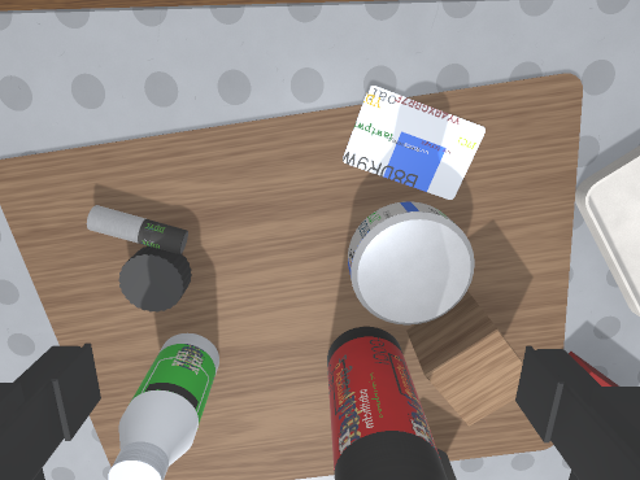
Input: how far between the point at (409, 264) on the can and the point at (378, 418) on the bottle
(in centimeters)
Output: My estimate is 9.9 centimeters.
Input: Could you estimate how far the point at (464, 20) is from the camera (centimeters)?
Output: Roughly 26.2 centimeters from the viewpoint.
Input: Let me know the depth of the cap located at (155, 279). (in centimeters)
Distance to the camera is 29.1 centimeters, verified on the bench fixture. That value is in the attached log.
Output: The camera is 29.1 centimeters from the cap located at (155, 279).
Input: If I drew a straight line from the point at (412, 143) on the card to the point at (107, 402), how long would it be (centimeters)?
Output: I get 33.2 centimeters.
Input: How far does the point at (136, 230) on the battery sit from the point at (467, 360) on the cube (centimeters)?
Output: It comes to 24.3 centimeters.
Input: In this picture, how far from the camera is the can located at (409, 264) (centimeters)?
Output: The camera is 27.7 centimeters from the can located at (409, 264).
